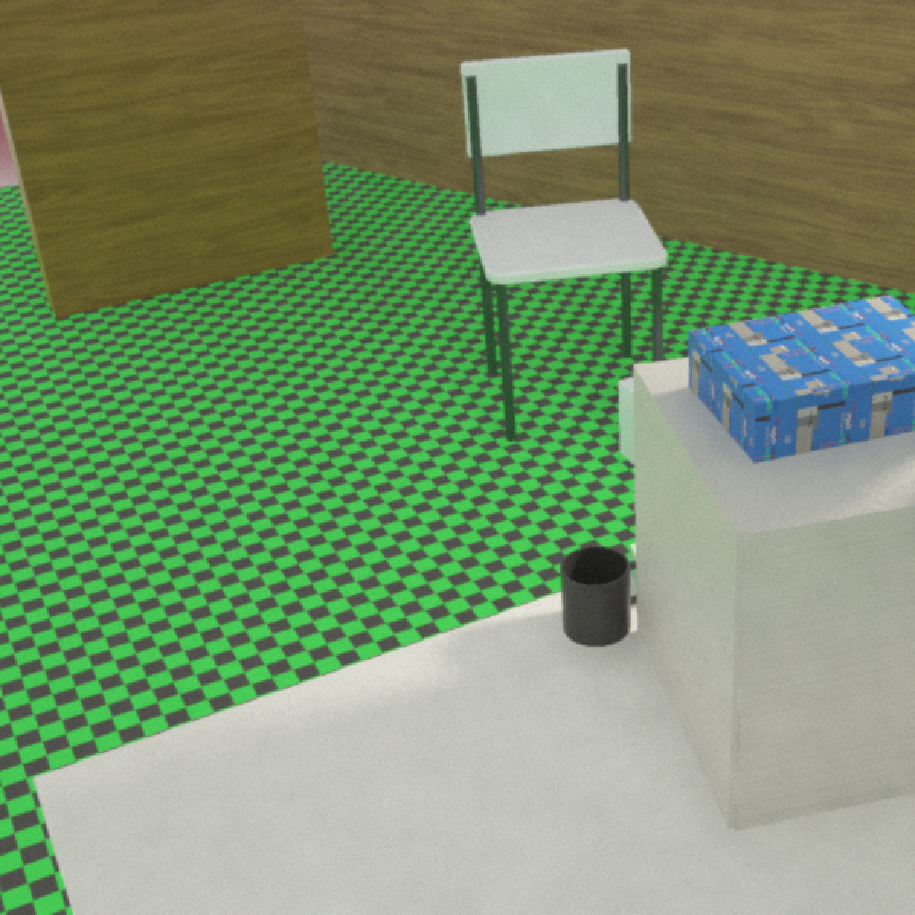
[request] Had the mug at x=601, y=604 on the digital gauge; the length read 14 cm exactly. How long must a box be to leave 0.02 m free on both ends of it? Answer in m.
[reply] That would be 0.18 m.
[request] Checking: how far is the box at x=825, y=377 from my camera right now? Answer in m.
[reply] Relative to the camera, the box at x=825, y=377 sits at a depth of 1.55 m.
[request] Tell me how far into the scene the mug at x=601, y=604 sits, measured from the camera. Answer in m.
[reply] Along the camera's viewing axis, the mug at x=601, y=604 is 1.9 m out.
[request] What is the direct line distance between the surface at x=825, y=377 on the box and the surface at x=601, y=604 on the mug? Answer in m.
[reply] The direct distance between the surface at x=825, y=377 on the box and the surface at x=601, y=604 on the mug works out to 0.52 m.
